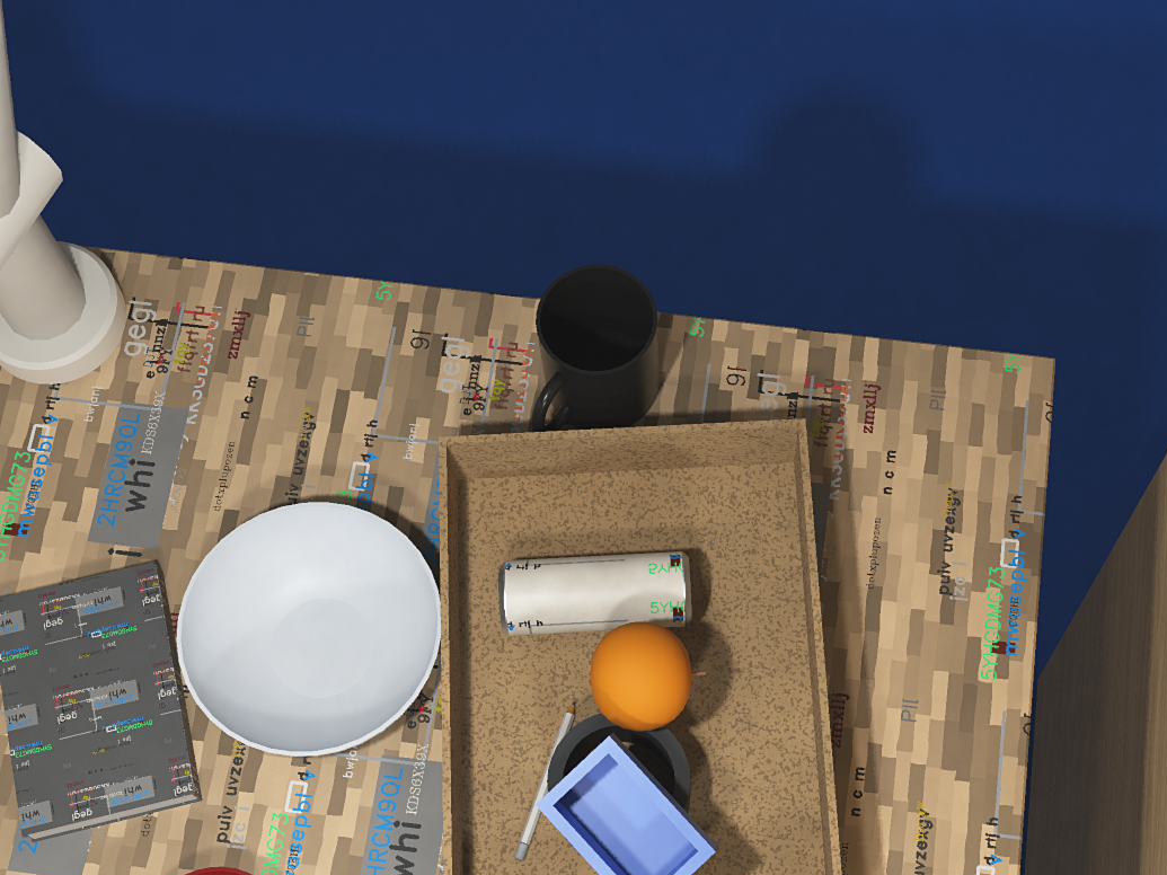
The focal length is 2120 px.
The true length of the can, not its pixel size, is 0.13 m.
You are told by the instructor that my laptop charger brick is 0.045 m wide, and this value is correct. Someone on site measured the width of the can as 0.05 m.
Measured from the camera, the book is 1.42 m away.
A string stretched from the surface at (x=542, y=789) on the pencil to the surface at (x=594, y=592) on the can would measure 0.14 m.
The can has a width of 0.05 m.
